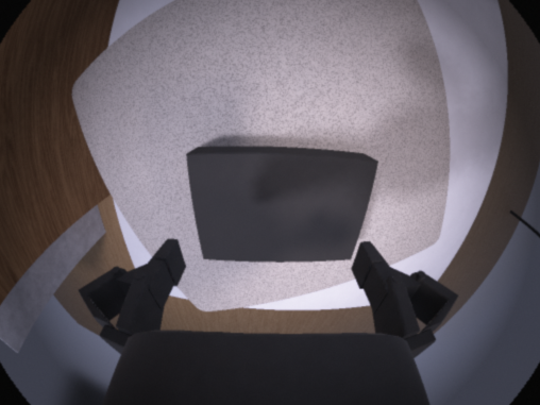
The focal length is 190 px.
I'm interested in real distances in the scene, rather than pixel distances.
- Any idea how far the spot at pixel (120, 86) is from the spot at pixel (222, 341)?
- 20.3 centimeters
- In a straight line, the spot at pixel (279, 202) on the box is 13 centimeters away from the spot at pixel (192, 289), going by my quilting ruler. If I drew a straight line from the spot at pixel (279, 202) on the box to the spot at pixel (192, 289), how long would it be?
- 13 centimeters
